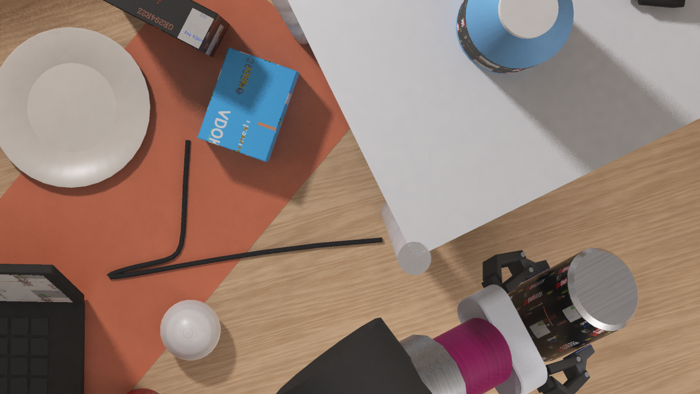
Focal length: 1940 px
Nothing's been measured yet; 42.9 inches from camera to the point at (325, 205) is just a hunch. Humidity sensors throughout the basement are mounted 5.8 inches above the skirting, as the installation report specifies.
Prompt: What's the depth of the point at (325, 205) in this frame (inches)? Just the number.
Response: 72.6

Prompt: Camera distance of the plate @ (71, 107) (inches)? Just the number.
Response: 72.3

